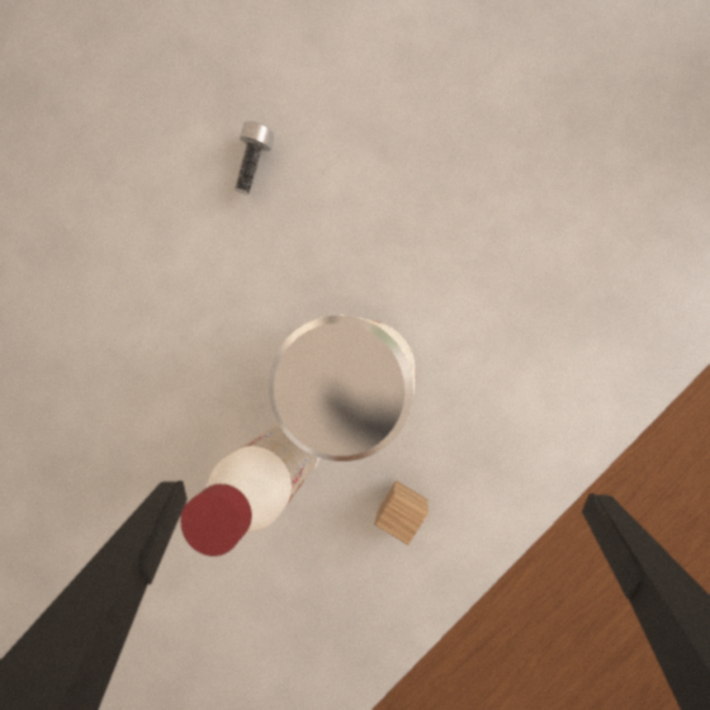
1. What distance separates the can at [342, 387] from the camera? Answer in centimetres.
22
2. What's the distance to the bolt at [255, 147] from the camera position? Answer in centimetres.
31.6
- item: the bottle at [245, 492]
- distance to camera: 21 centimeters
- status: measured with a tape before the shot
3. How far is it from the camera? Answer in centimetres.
21
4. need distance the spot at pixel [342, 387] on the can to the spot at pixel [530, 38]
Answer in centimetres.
25.9
